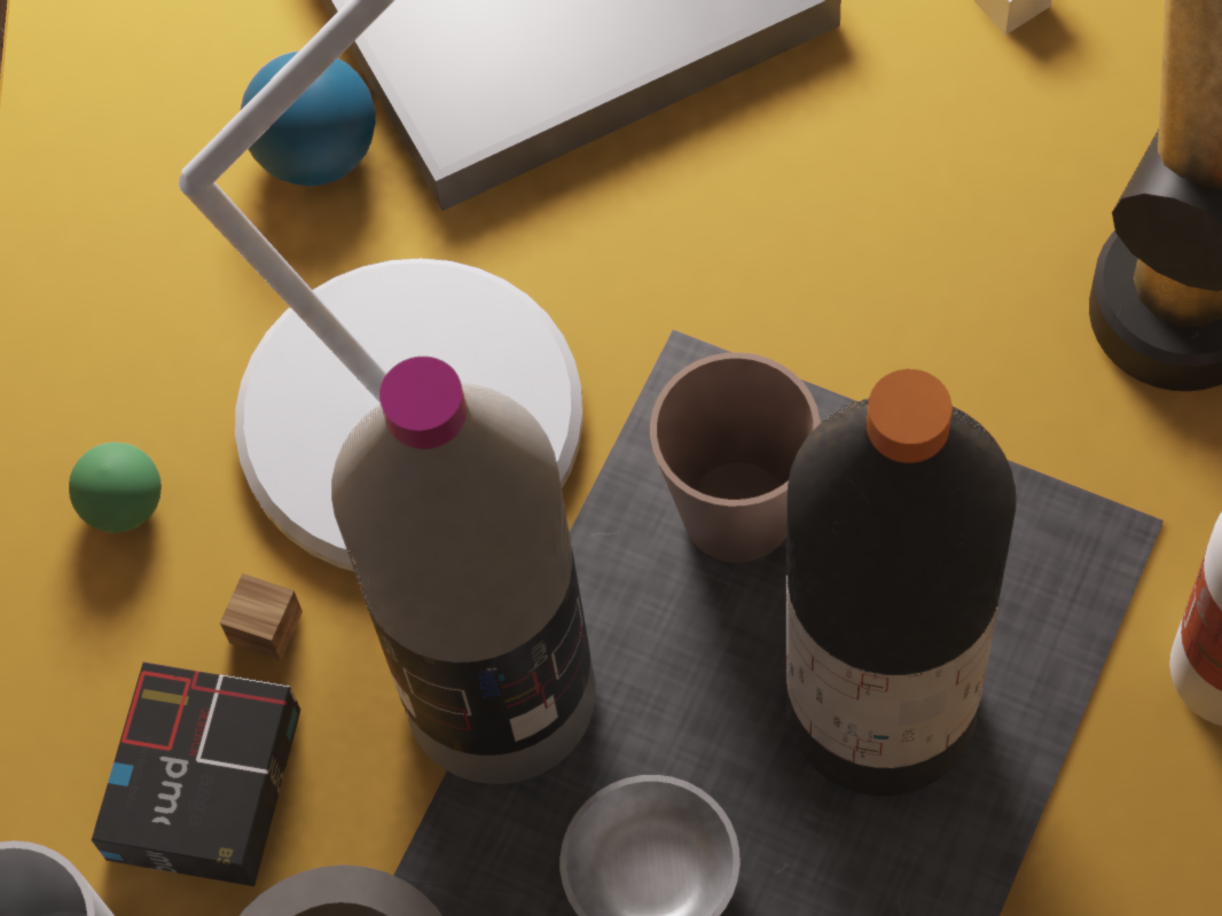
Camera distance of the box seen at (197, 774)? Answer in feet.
Approximately 4 feet.
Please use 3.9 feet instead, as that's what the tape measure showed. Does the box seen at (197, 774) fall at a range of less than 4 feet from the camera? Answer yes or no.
Yes.
